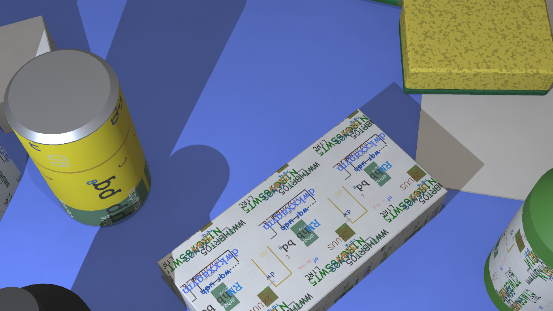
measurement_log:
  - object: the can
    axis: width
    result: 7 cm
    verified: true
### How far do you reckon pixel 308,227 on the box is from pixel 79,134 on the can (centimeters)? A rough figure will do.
17 cm

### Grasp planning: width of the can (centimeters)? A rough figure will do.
7 cm

